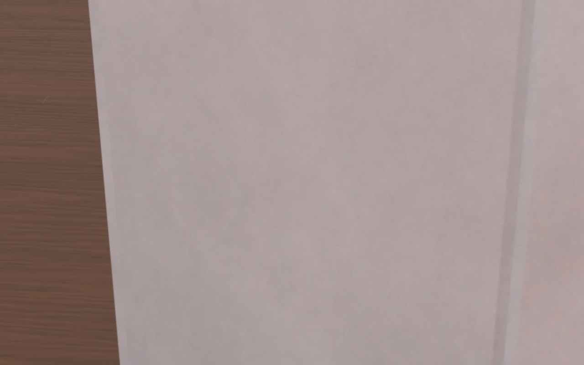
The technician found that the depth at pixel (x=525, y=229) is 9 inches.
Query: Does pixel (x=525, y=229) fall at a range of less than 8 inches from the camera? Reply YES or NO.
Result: NO
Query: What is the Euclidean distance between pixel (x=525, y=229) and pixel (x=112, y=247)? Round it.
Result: It comes to 6 inches.
